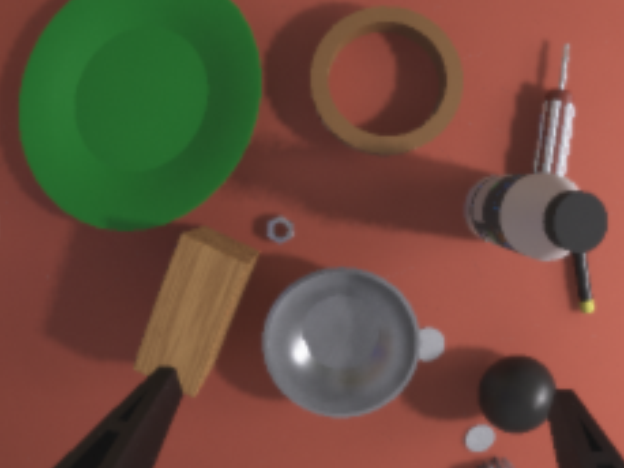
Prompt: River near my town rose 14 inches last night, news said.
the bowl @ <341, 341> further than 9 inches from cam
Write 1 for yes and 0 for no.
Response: 1

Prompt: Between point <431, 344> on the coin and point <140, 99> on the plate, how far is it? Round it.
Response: A straight line from point <140, 99> on the plate to point <431, 344> on the coin would be 10 inches long.

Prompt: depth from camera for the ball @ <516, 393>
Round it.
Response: In camera coordinates, the ball @ <516, 393> has a depth of 12 inches.

